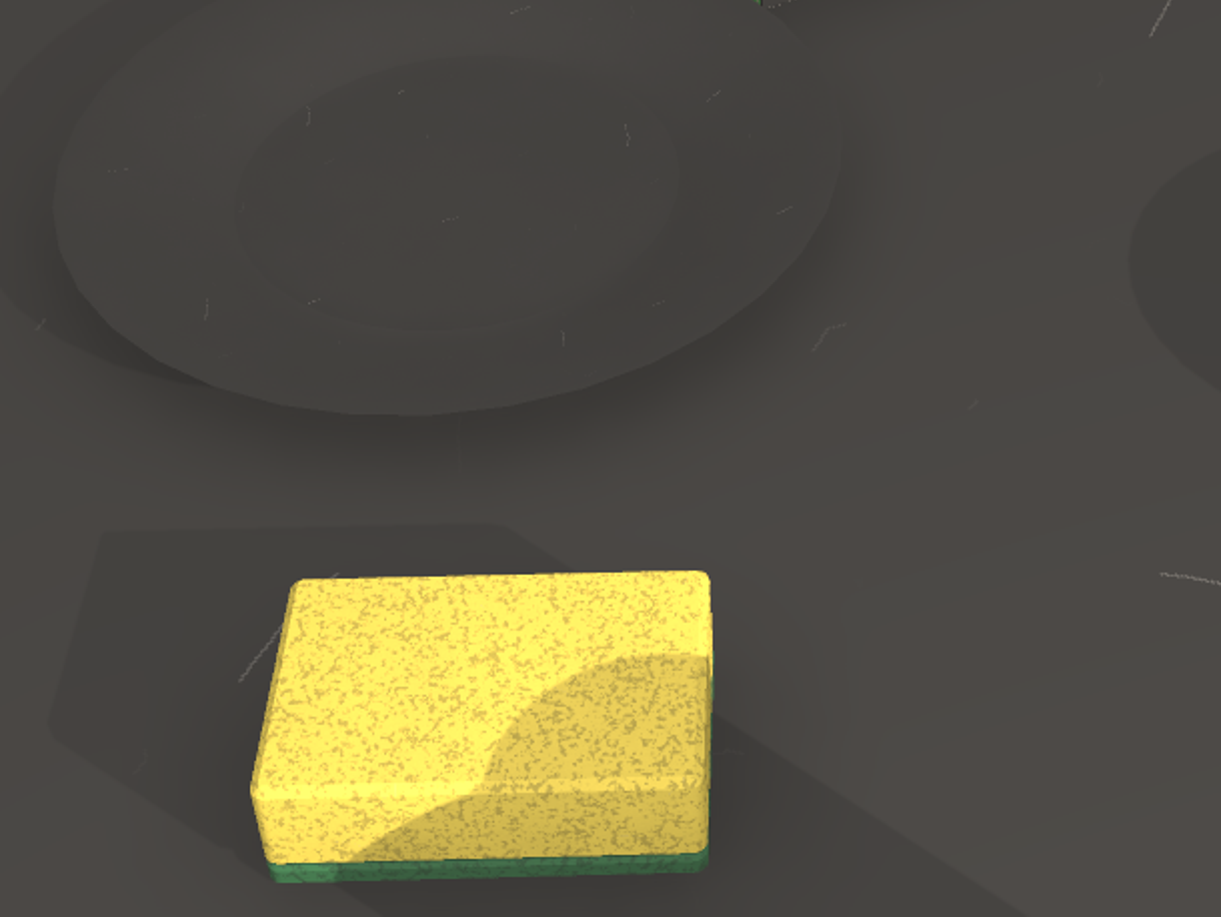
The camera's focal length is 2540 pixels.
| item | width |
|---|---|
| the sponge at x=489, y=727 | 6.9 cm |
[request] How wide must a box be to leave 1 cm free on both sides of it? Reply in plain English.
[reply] It works out to 8.9 cm.
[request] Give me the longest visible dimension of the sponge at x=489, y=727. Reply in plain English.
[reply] 9.9 cm end to end.
